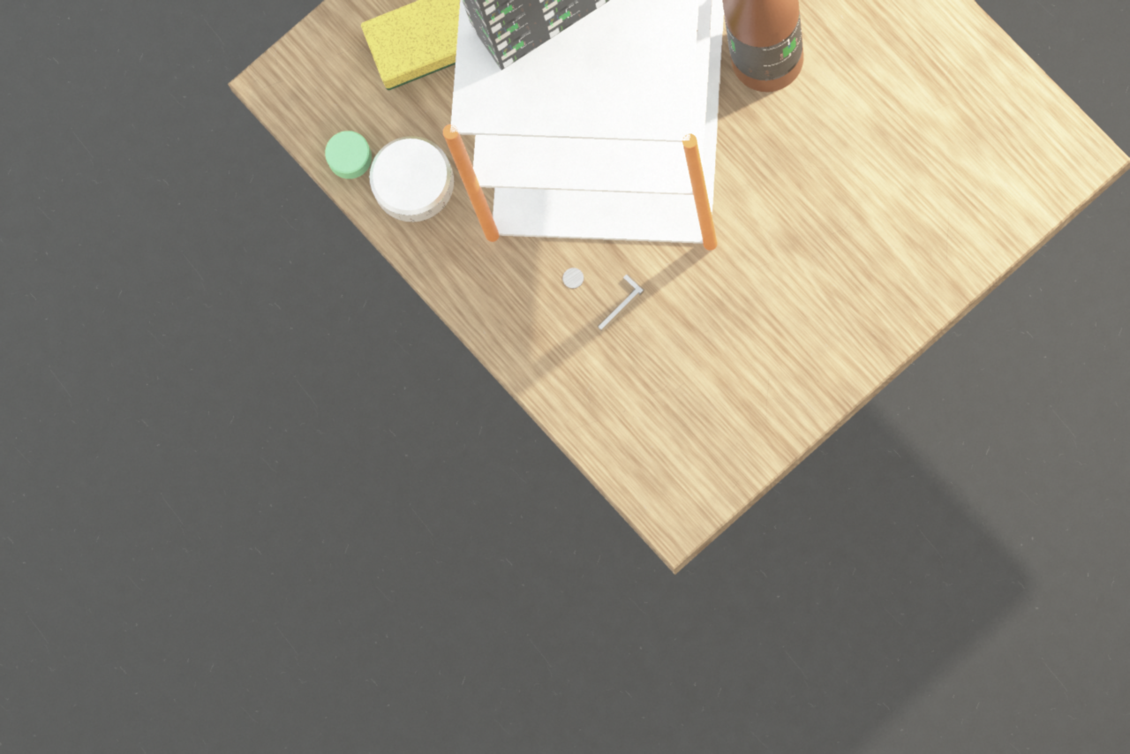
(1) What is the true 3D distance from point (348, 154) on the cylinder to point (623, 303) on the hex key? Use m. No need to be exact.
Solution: 0.3 m
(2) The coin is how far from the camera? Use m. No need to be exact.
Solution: 4 m
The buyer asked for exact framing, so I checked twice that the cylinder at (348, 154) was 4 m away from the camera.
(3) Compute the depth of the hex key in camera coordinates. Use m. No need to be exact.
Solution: 4 m
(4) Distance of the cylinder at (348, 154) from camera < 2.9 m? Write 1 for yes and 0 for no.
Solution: 0
